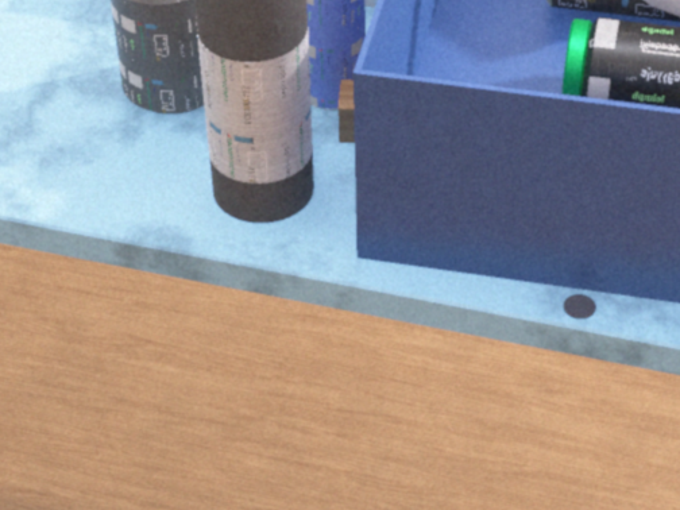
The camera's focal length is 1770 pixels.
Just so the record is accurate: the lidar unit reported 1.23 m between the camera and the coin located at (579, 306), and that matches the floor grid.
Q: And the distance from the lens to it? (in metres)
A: 1.23 m
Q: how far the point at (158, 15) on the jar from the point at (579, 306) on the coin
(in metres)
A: about 0.38 m
